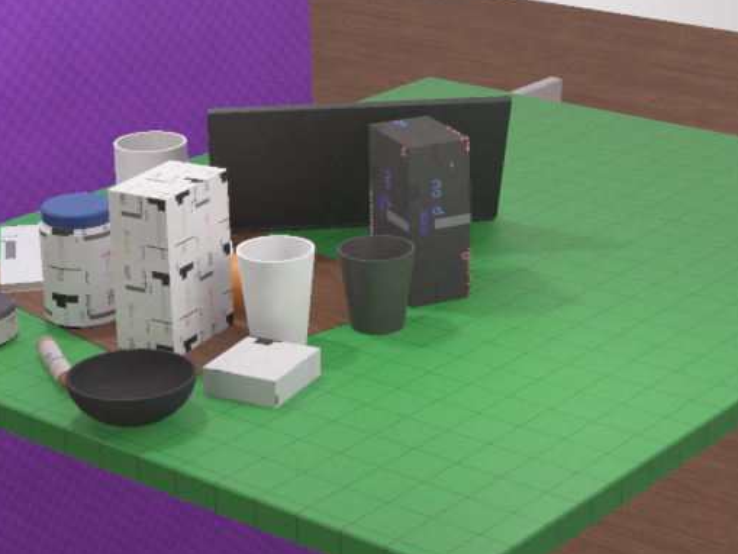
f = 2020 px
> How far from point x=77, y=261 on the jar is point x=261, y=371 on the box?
0.26 metres
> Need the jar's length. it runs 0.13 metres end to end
0.13 metres
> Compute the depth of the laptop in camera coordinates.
2.11 metres
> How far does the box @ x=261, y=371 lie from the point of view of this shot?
1.77 metres
